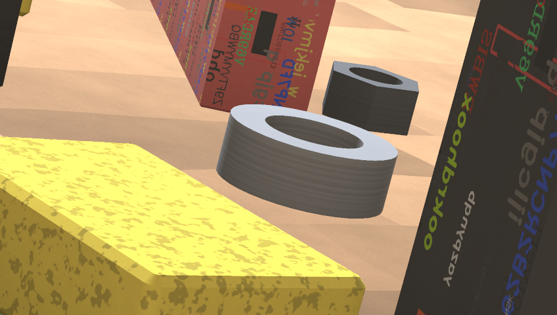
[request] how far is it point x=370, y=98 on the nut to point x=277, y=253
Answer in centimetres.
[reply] 32.1
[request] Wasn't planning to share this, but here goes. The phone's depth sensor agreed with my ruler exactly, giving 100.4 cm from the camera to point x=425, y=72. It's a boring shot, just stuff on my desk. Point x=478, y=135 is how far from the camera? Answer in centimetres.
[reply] 57.6
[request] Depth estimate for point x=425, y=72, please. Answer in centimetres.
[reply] 100.4
